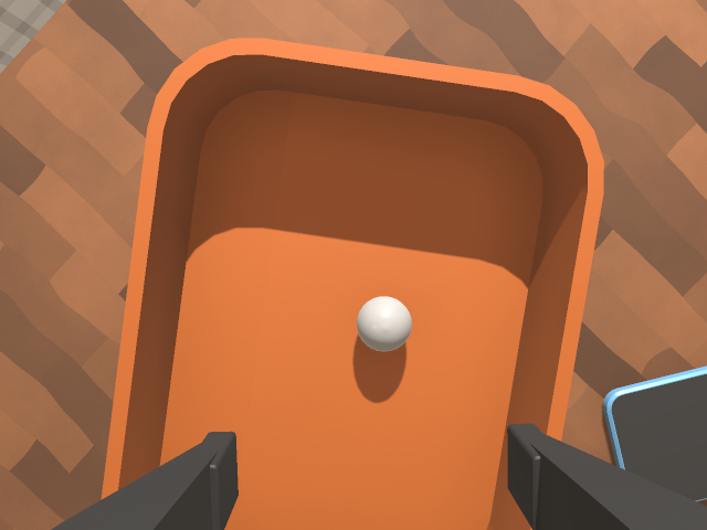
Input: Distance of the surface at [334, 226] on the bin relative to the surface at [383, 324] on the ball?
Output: 6.7 cm
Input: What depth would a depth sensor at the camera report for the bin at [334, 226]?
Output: 31.3 cm
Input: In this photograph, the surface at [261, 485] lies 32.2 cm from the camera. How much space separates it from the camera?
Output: 32.2 cm
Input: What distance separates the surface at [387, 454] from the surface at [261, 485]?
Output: 7.8 cm
